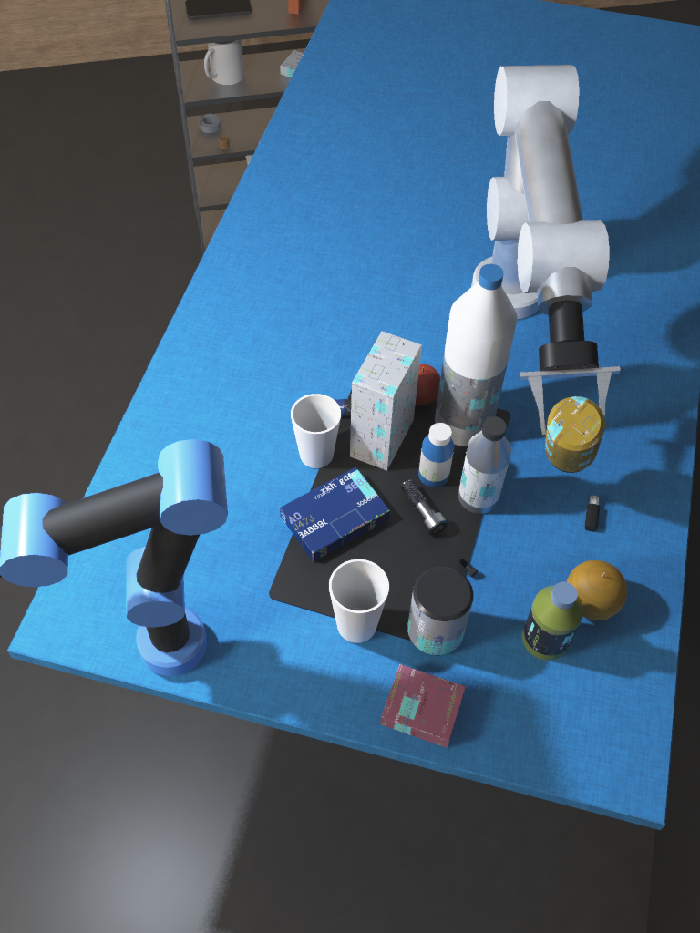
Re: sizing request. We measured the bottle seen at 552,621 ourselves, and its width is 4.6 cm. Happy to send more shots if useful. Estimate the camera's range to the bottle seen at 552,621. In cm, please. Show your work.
Actual span ≈ 4.6 cm, as given
Endpoints: (530, 611), (576, 629)
Span in pixels = √((576 - 530)² + (629 - 611)²) = 49 px
Focal length ≈ 990 px
Depth = focal length · actual span / span in pixels = 990 · 4.6 / 49 = 92.9 cm
